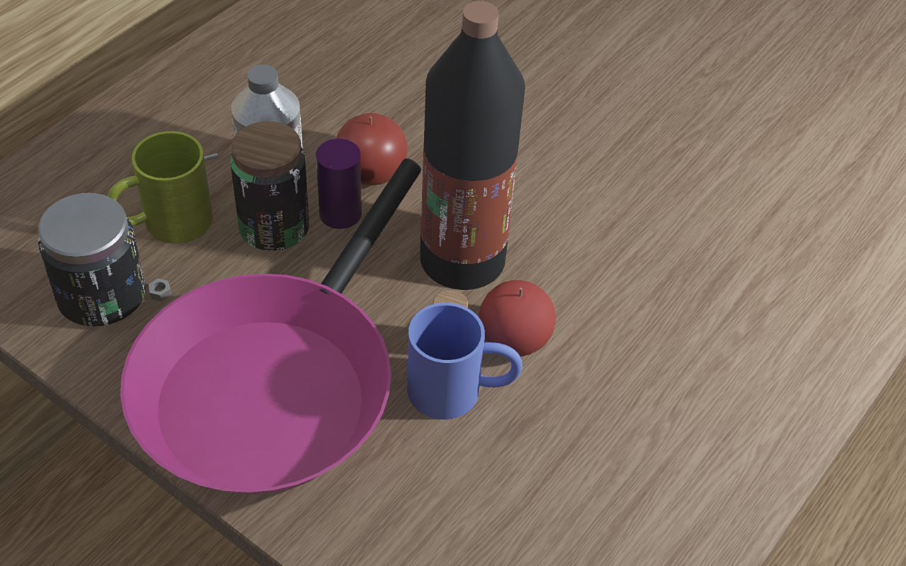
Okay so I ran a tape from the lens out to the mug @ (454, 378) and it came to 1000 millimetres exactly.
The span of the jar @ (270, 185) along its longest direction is 120 millimetres.
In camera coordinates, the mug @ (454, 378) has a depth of 1000 millimetres.
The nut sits 1117 millimetres from the camera.
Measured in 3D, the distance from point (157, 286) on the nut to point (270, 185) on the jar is 140 millimetres.
